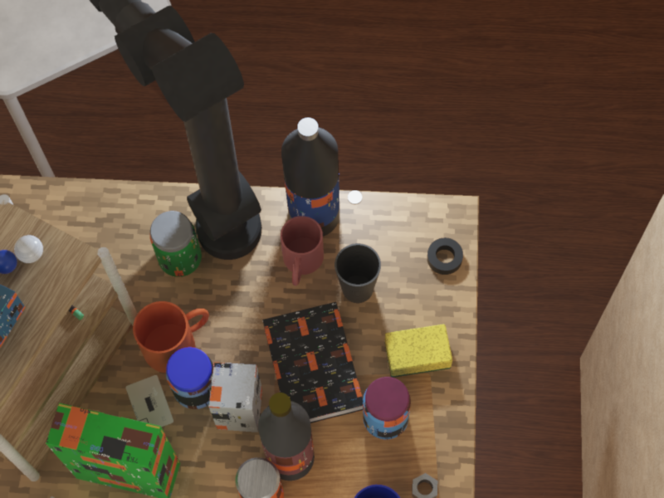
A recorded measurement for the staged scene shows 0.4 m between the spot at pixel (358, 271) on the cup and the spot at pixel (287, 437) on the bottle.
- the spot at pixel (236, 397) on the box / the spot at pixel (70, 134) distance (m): 1.49
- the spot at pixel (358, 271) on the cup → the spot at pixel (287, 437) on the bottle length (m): 0.4
